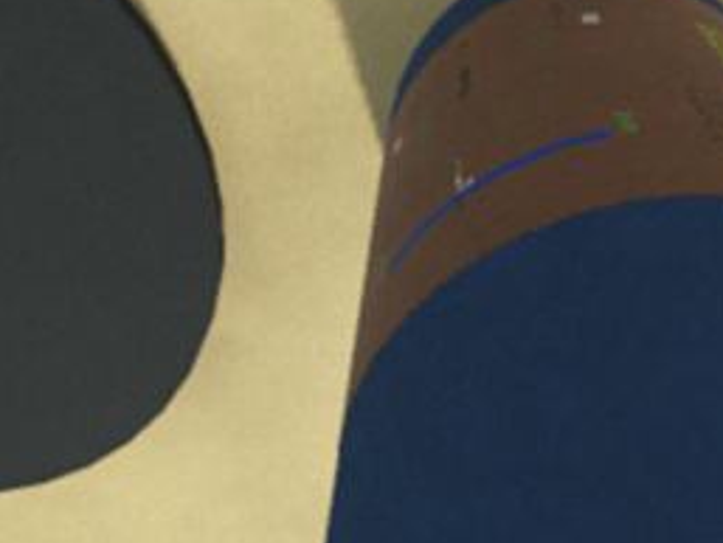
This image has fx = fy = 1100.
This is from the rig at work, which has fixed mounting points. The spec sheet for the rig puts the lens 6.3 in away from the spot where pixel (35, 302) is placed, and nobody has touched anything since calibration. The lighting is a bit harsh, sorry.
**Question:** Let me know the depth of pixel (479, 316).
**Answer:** The depth is 2.7 in.

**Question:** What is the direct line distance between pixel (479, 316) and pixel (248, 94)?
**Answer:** It comes to 3.4 in.

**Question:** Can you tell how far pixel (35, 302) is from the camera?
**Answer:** That's 6.3 in.

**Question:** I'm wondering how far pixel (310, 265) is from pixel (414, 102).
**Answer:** Straight line: 1.7 in.

